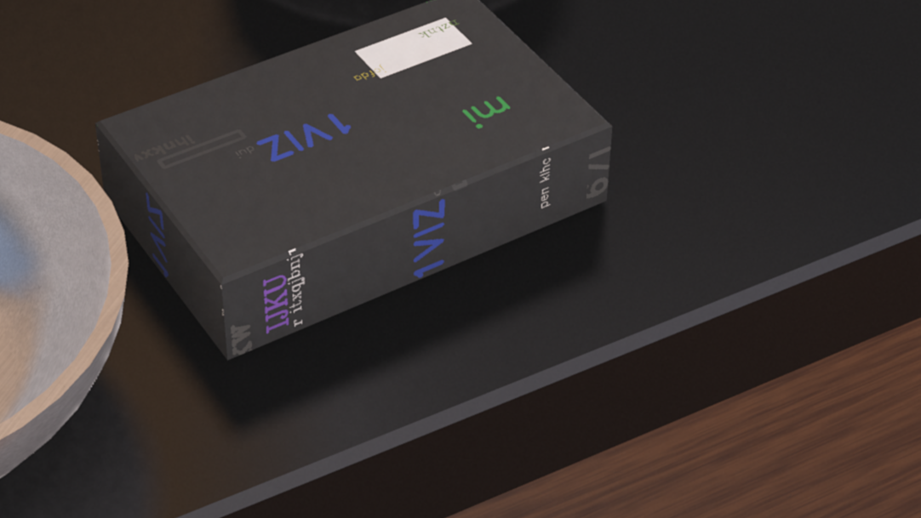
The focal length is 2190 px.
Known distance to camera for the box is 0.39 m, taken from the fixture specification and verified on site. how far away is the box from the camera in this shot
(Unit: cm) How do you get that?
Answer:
Distance from the camera ≈ 39.0 cm (your figure)
There's nothing to calculate: the depth is 39.0 cm.
